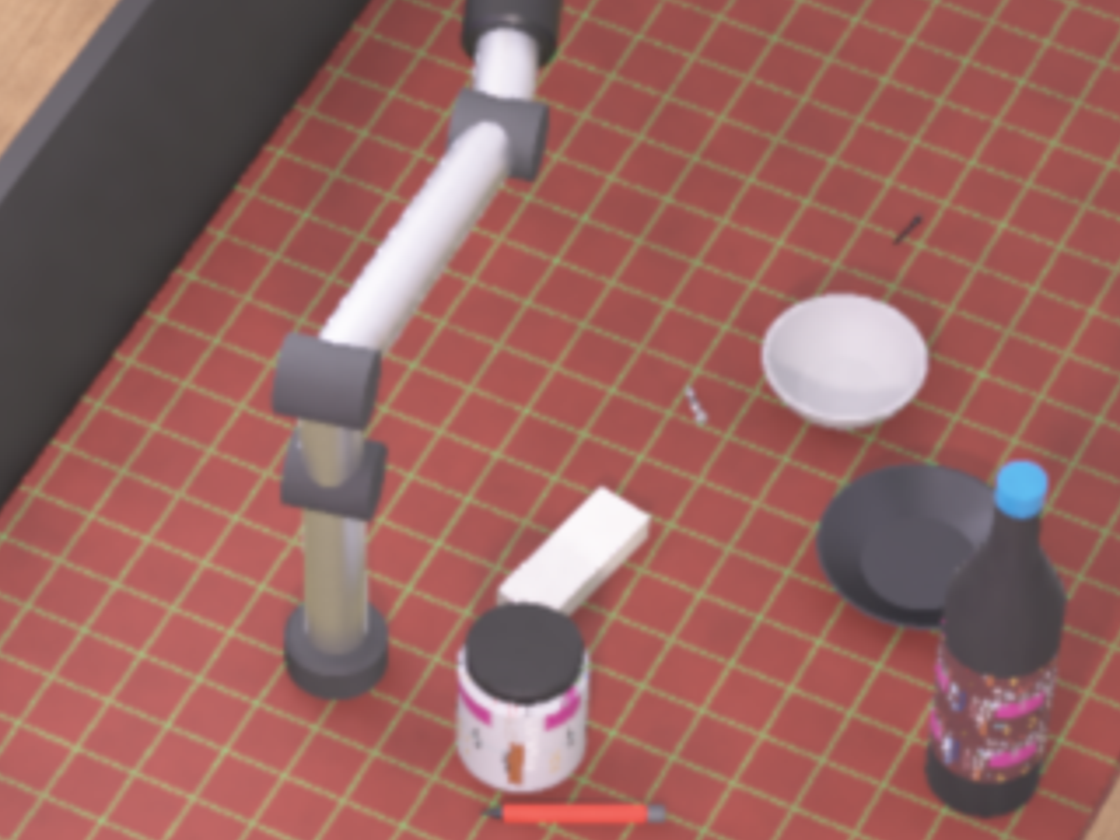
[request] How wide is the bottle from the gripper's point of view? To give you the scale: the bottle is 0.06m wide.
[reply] 0.06m.
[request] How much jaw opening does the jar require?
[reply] 0.07m.
